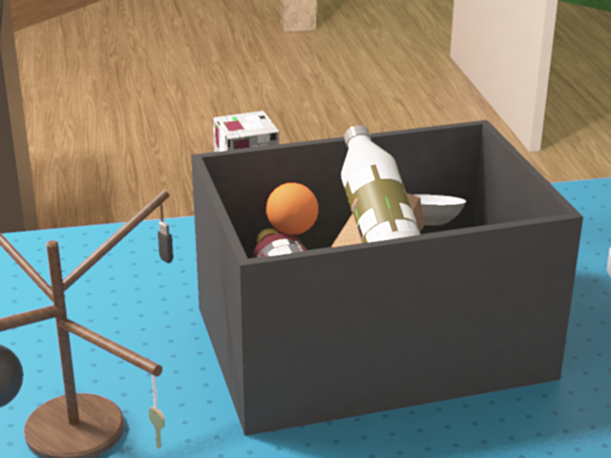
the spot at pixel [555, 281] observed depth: 1285 mm
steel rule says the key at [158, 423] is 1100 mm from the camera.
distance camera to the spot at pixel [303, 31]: 4421 mm
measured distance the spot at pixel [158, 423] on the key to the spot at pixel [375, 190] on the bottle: 348 mm
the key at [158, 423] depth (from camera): 1100 mm
